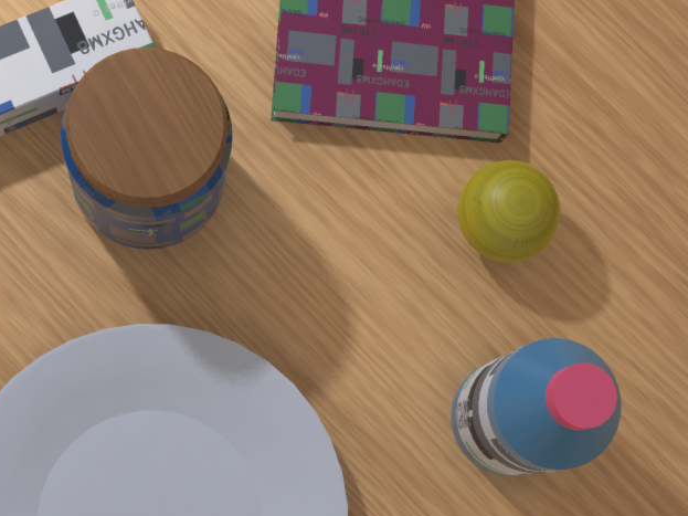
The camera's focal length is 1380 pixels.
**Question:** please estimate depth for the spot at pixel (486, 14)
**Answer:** 0.8 m

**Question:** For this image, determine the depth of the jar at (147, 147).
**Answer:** 0.67 m

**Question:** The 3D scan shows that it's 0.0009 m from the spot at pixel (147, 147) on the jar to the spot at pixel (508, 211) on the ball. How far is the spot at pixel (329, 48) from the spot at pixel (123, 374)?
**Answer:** 0.22 m

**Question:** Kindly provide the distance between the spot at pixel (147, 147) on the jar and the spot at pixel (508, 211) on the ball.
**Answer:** I think there's been a mix-up: it looks like 0.2 m, not 0.0009 m.

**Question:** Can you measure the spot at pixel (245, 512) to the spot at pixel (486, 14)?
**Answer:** 0.31 m

